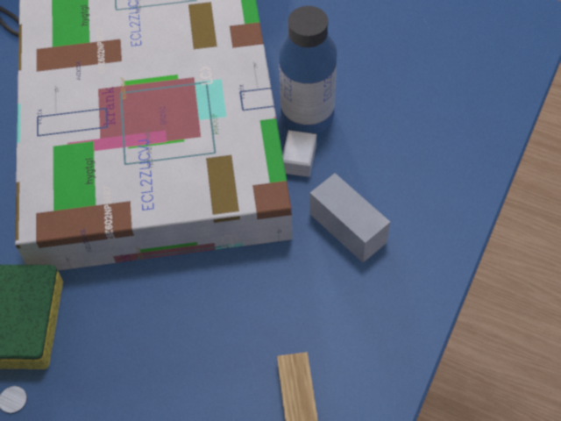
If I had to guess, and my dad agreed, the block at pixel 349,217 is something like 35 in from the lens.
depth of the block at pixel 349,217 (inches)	26.6
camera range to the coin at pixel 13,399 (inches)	25.1
